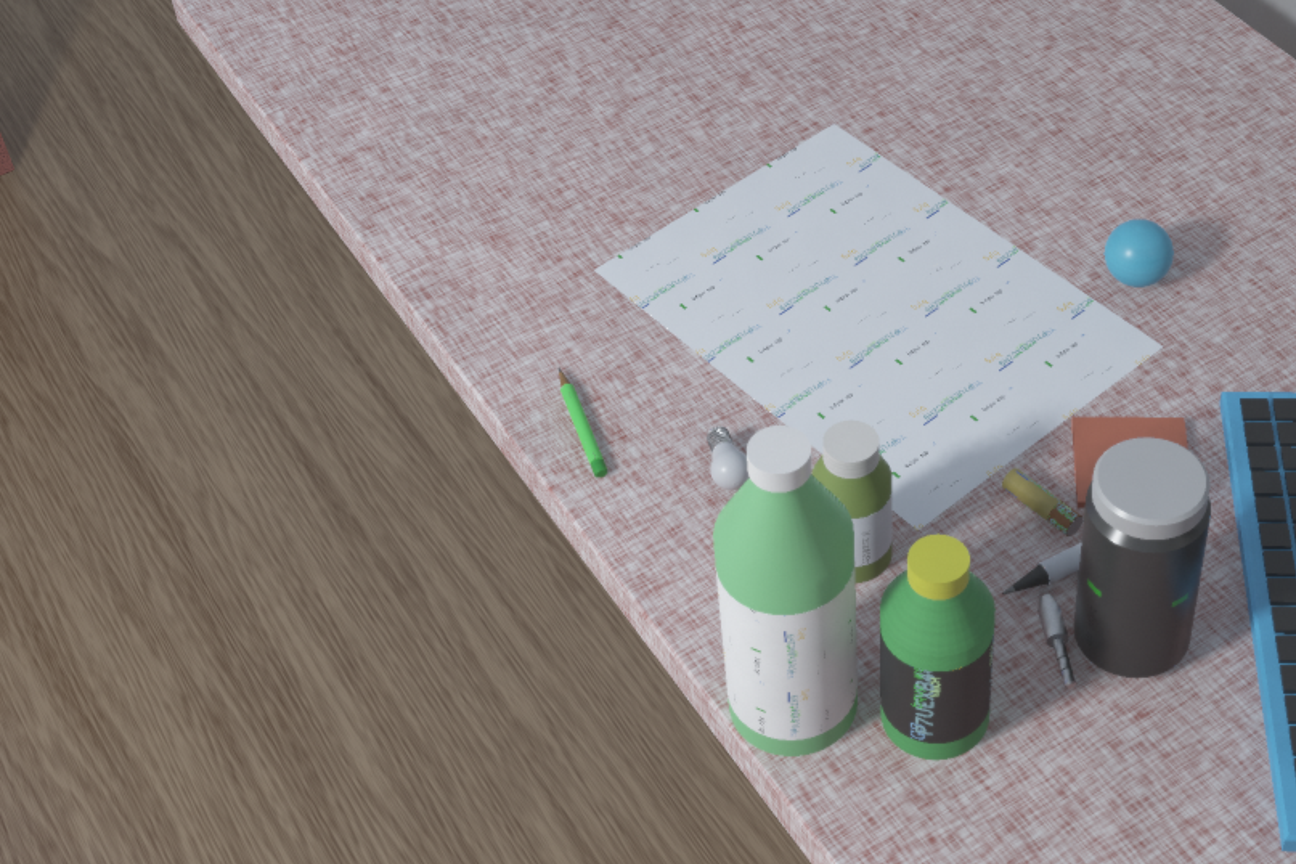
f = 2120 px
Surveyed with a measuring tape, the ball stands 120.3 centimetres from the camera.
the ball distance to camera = 120.3 centimetres
